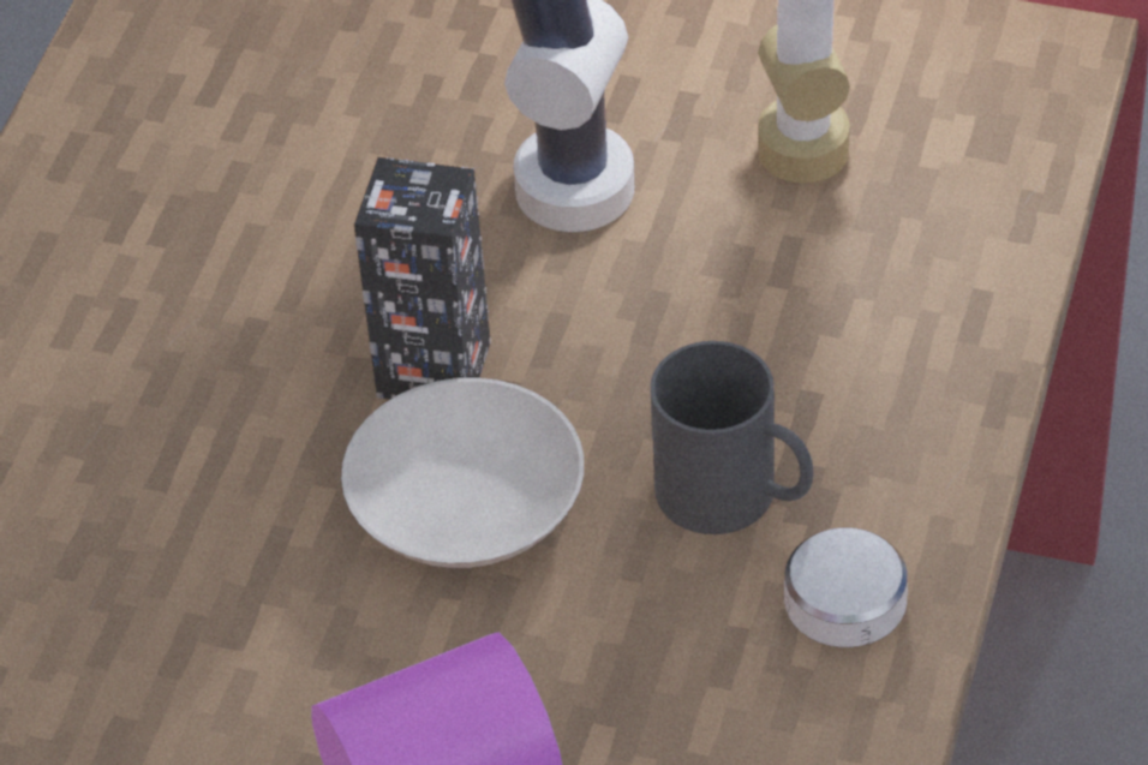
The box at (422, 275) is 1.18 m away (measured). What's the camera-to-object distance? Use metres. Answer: 1.18
